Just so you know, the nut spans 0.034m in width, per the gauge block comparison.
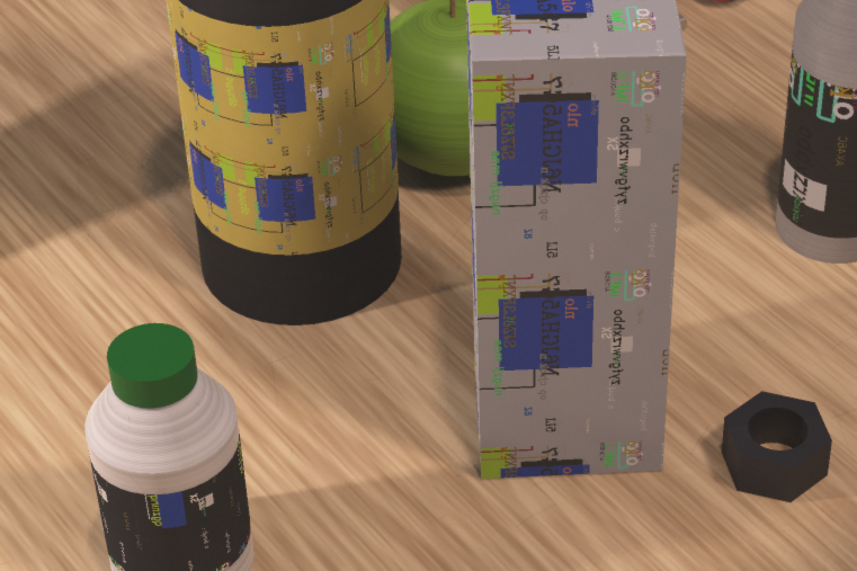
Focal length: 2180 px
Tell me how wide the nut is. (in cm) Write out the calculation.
Actual size ≈ 3.4 cm (your figure)
So the width is 3.4 cm.
